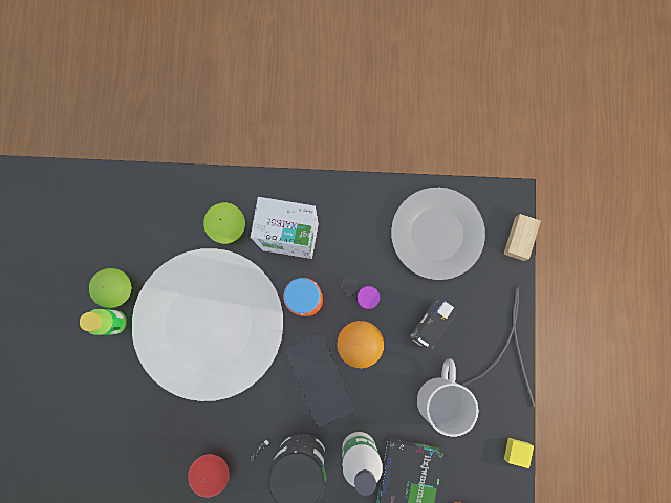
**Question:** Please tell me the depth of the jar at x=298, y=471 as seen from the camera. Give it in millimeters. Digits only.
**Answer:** 879

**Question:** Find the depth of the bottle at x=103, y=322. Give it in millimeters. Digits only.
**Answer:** 969

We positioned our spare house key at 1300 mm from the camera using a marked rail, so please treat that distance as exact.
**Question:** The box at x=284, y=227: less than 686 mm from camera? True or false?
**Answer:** false

